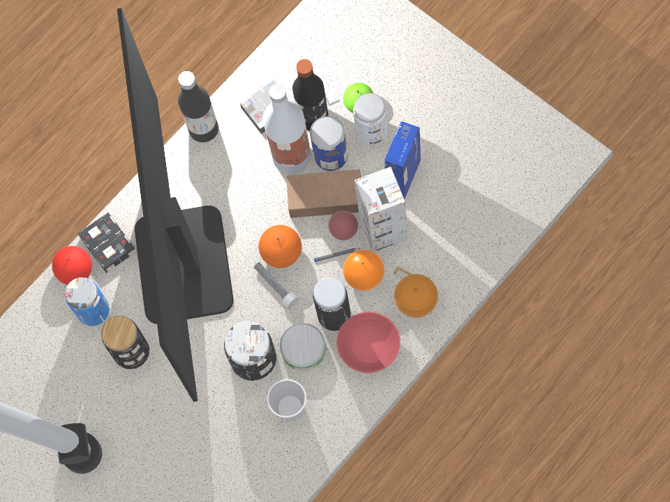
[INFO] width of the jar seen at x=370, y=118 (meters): 0.06
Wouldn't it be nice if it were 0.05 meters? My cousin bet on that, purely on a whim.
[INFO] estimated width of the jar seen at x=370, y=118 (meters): 0.06
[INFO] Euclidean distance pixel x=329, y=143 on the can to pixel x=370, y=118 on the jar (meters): 0.09
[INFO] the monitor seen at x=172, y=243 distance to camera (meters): 2.92
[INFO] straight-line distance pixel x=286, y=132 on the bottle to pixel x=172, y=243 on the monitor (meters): 0.29
